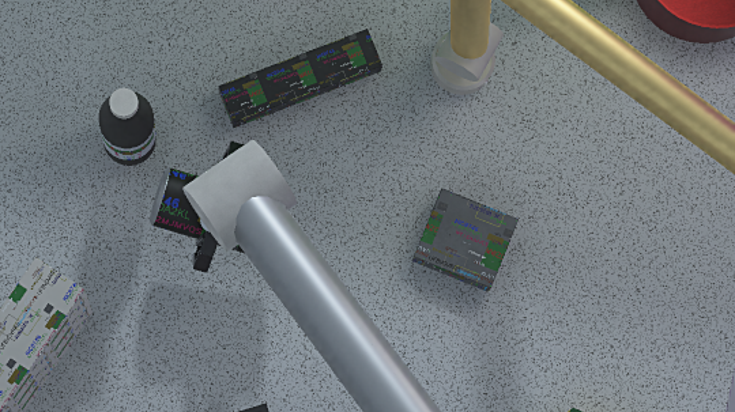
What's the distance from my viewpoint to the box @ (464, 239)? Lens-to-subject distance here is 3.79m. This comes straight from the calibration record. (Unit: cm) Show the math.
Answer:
Distance from the camera = 379.0 cm, as given
So the depth is 379.0 cm.
